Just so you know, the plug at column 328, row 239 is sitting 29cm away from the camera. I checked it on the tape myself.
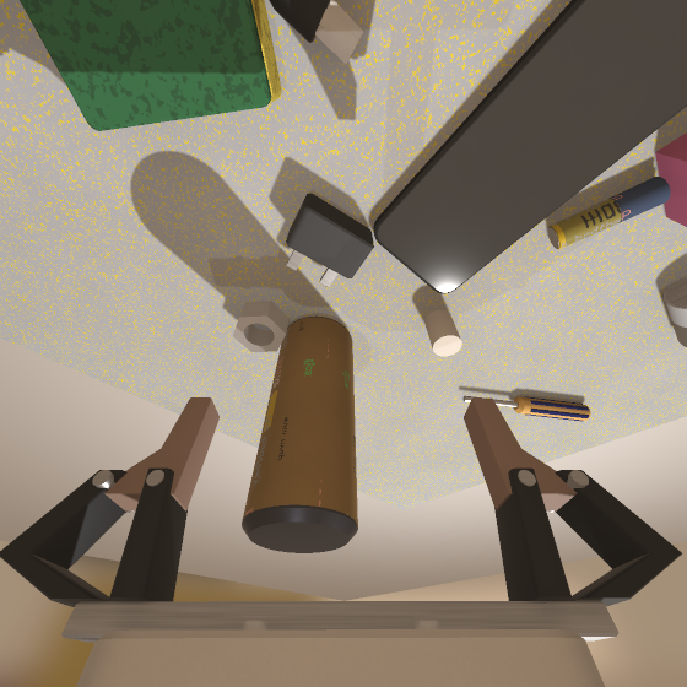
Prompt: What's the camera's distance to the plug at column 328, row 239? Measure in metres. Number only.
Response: 0.29

